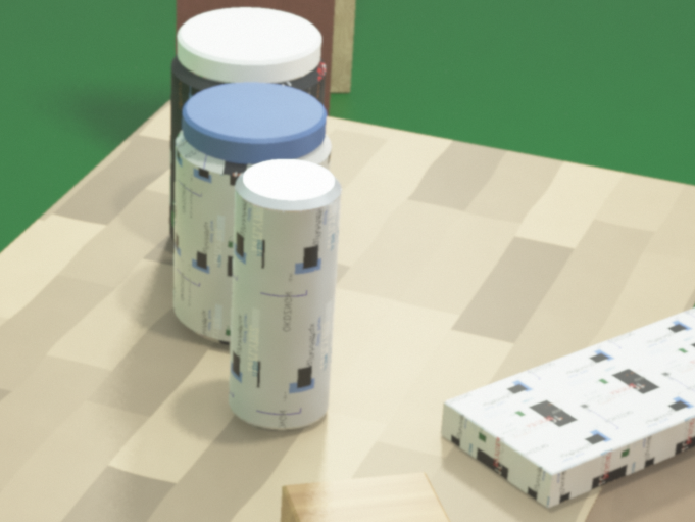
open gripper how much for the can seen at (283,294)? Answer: 5.2 cm
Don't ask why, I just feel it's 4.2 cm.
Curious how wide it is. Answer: 5.2 cm
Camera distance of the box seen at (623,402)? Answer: 113.5 cm
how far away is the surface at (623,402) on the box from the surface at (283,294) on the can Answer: 18.9 cm
